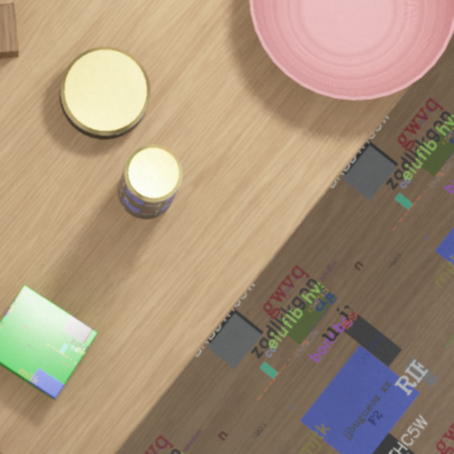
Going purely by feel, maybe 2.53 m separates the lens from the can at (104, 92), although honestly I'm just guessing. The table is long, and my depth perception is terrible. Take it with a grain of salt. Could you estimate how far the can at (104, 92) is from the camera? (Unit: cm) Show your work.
Real size ≈ 8.4 cm
Endpoints: (60, 93), (149, 93)
Size in the image = 149 − 60 = 89 px
Focal length ≈ 3240 px
Distance from the camera = focal length × real size ÷ size in the image = 3240 × 8.4 ÷ 89 = 305.8 cm
